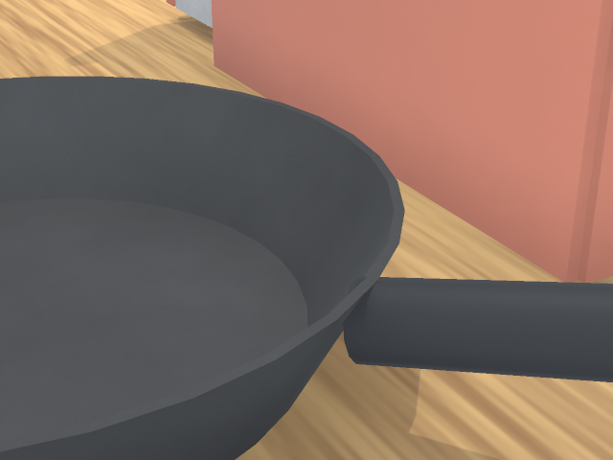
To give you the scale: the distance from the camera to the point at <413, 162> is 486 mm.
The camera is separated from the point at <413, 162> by 486 mm.
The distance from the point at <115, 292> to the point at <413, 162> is 172 mm.
